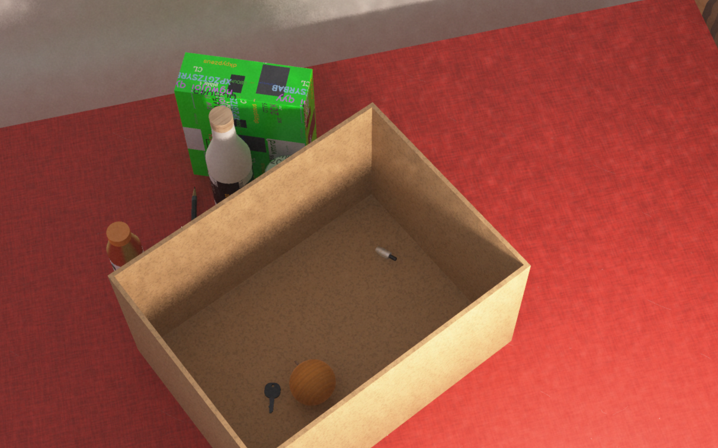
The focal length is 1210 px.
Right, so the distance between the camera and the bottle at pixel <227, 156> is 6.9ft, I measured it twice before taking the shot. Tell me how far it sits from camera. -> 6.9ft
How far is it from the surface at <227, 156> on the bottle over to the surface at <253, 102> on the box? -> approximately 0.3ft
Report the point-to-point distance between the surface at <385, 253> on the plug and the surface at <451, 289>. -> approximately 0.5ft
